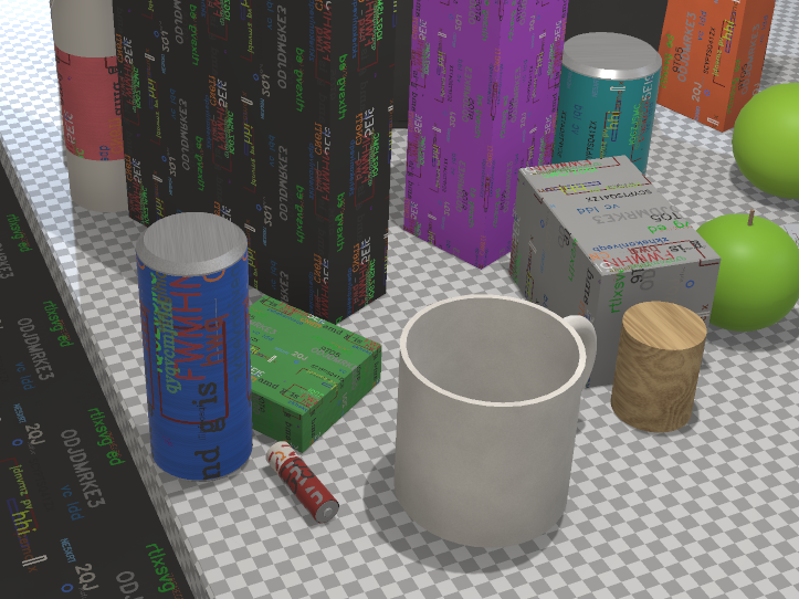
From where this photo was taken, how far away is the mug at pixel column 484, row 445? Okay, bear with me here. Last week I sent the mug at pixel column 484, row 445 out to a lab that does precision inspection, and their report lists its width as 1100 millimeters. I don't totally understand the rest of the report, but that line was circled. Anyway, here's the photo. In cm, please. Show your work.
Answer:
1100 millimeters can't be right, so I'll go by the picture.
Actual span ~ 8.5 cm
Opposite edges: (398, 403), (575, 438)
Span in pixels = sqrt((575 - 398)**2 + (438 - 403)**2) = 180 px
Focal length ~ 1350 px
Depth = focal length * actual span / span in pixels = 1350 * 8.5 / 180 = 63.8 cm
